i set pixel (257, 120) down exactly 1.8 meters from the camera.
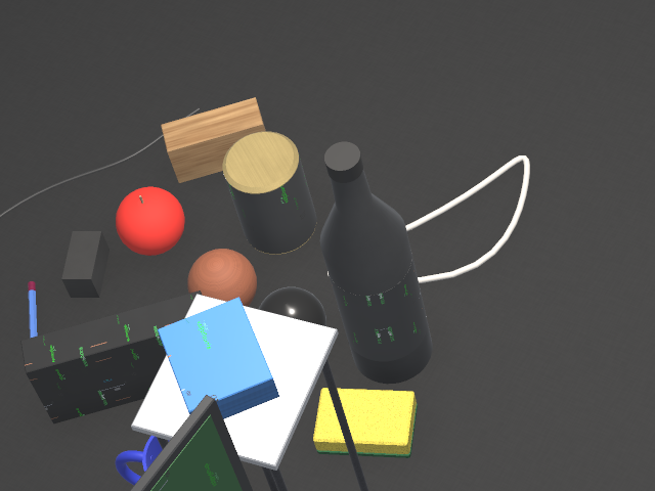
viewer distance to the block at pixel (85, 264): 1.76 meters
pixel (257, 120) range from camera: 1.8 meters
